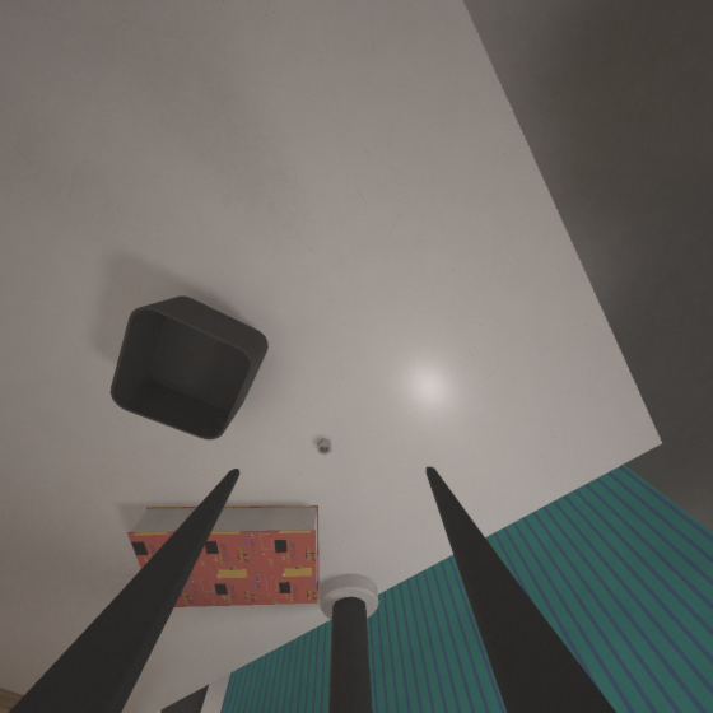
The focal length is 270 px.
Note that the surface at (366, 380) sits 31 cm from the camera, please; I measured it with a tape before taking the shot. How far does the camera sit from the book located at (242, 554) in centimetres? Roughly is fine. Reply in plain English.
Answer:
The book located at (242, 554) sits 36 cm from the camera.
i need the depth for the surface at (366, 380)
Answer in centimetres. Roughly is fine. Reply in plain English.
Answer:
The z-distance from the camera to the surface at (366, 380) is 31 cm.
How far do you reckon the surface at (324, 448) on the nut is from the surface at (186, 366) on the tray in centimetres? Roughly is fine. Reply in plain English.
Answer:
Taking depth into account, the surface at (324, 448) on the nut and the surface at (186, 366) on the tray are 19 cm apart.
